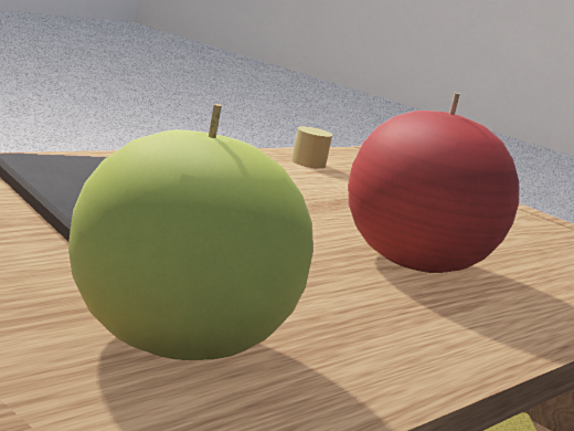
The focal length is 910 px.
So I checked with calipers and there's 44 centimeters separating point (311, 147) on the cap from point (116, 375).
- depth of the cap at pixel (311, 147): 77 centimeters
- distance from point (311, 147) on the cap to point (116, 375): 44 centimeters
